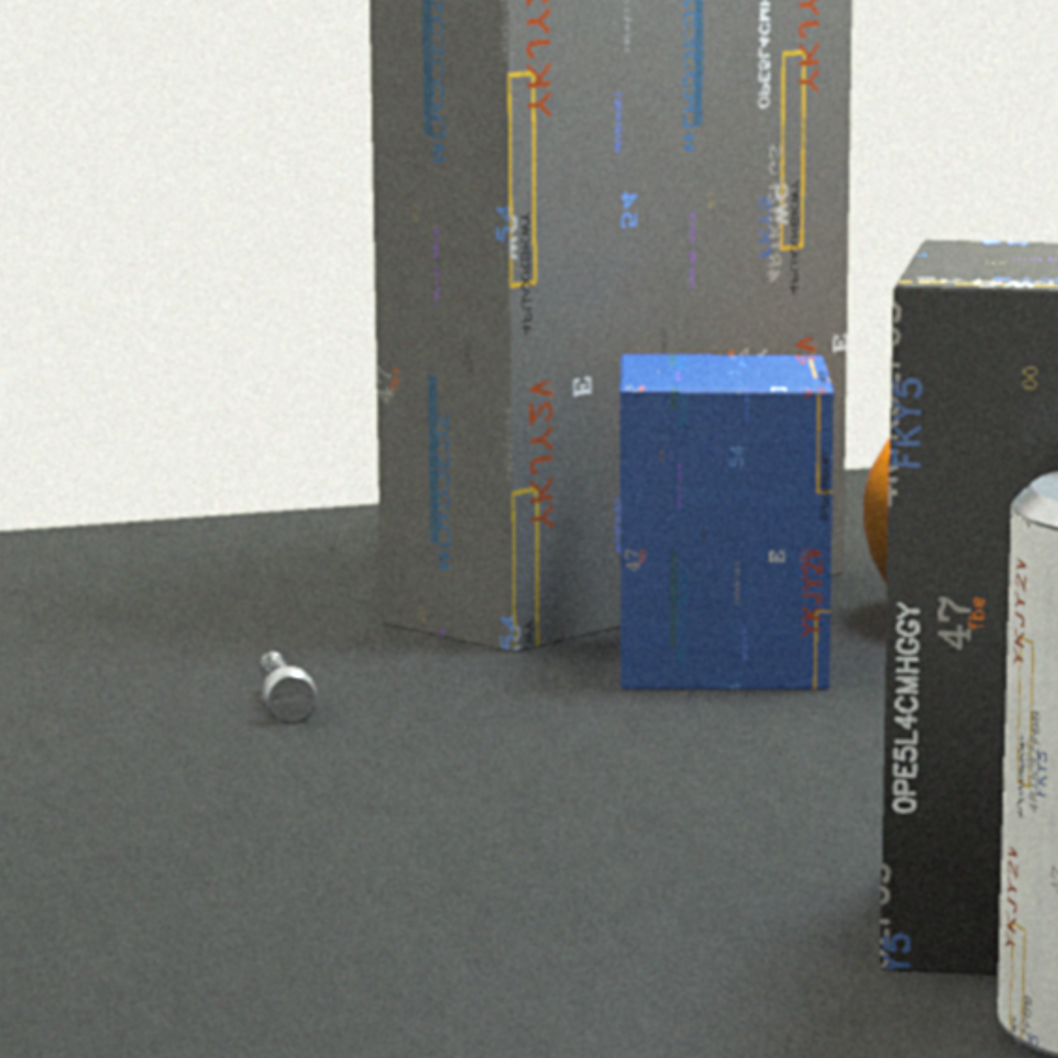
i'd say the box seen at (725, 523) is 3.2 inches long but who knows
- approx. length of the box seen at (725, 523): 4 inches.
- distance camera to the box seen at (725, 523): 43.5 inches.
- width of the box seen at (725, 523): 2.4 inches.
